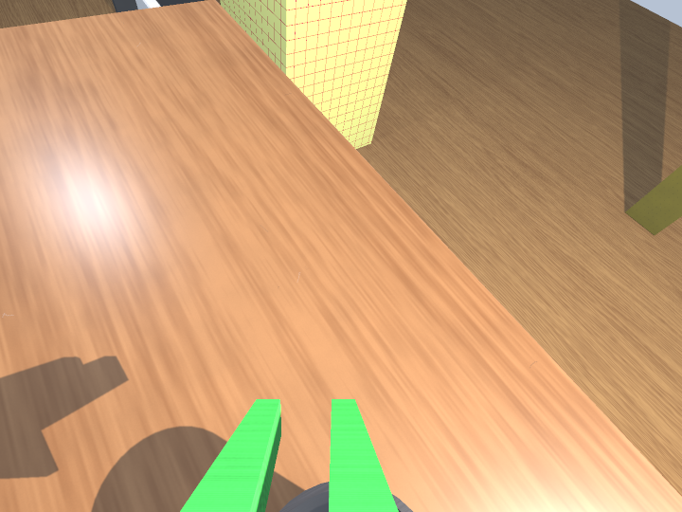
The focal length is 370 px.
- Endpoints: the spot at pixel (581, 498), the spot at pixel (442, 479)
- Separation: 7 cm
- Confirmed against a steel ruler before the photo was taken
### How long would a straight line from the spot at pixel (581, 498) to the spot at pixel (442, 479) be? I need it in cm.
7 cm

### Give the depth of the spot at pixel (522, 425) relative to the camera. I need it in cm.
Approximately 19.6 cm

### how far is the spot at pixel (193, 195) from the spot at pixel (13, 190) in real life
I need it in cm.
Approximately 11 cm

